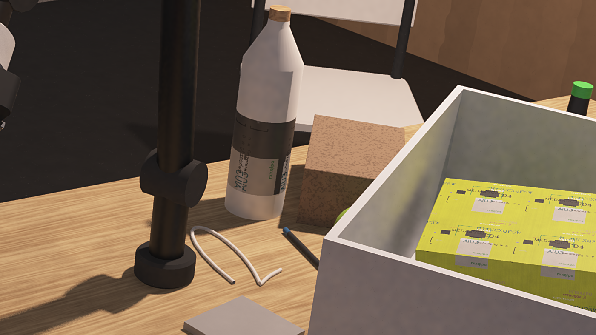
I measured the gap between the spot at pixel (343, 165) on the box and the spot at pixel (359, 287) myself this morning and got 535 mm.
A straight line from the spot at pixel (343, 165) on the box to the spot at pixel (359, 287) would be 535 mm long.
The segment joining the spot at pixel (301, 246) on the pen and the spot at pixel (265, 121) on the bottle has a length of 185 mm.
